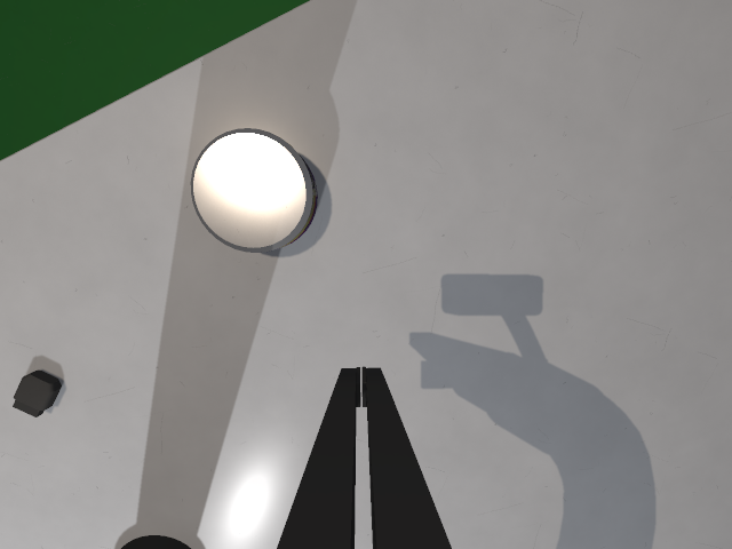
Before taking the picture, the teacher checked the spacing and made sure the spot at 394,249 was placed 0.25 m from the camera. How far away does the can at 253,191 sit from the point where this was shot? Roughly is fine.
around 0.2 m
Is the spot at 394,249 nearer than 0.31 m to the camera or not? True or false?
true
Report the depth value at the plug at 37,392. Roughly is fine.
around 0.25 m
